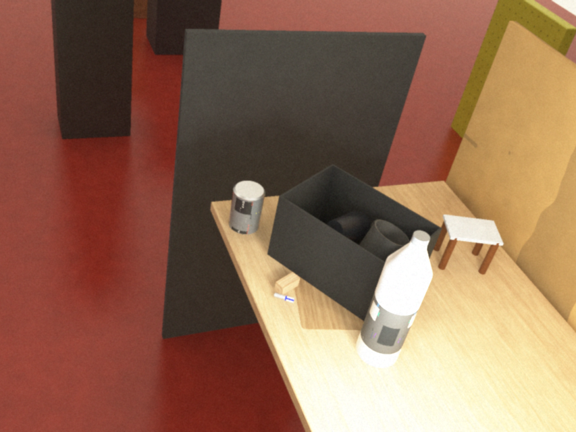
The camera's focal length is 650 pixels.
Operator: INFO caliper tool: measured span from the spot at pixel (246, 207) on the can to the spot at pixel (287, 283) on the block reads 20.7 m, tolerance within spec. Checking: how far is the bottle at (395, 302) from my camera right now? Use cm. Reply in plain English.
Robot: It's about 117.9 centimetres away.
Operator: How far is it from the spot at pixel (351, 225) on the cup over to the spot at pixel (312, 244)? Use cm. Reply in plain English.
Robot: 9.9 centimetres
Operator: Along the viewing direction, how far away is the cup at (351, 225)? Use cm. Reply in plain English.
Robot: Roughly 141.1 centimetres from the viewpoint.
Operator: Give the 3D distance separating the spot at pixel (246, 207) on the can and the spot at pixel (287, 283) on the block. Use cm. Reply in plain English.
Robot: Roughly 20.7 centimetres. The 20.7 m figure must have the wrong number or unit.
